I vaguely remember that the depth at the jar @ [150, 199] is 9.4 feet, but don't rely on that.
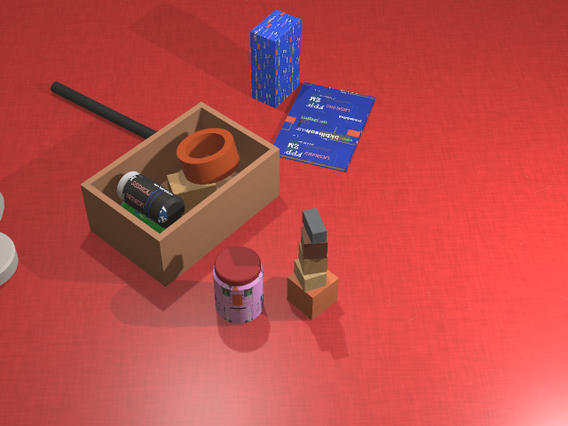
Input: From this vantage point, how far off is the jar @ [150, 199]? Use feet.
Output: Looks like 5.2 feet.
